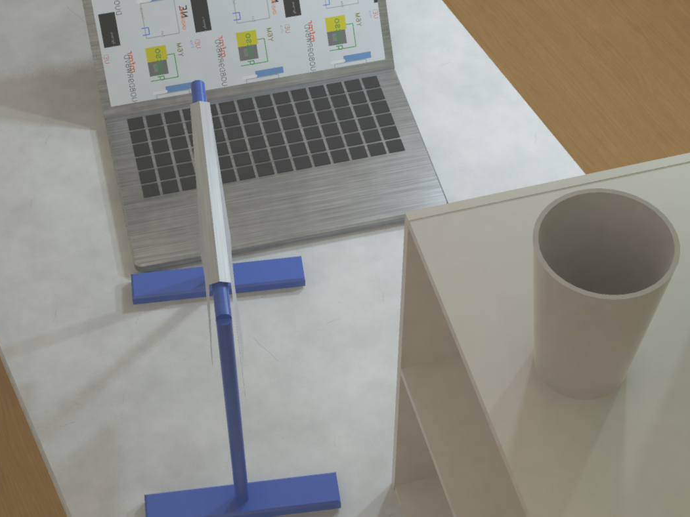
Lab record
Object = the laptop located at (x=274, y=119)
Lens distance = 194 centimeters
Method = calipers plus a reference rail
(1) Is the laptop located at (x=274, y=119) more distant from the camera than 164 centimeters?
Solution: yep
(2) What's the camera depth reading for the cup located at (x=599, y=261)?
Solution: 112 centimeters
